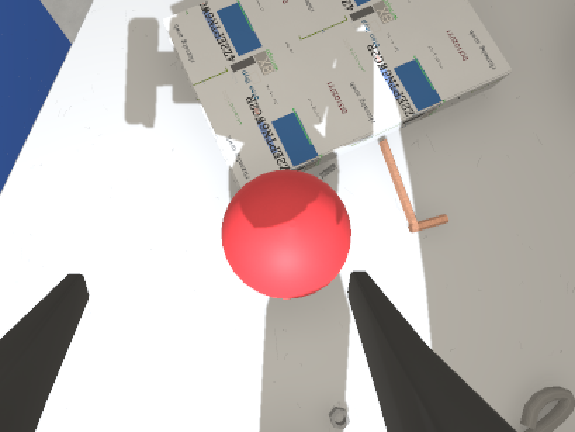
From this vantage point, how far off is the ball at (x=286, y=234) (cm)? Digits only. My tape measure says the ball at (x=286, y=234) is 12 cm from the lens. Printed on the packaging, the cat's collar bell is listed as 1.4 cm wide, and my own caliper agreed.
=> 12
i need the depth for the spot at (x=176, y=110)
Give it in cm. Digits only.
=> 17.4
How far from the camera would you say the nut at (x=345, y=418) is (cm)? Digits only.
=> 15.5
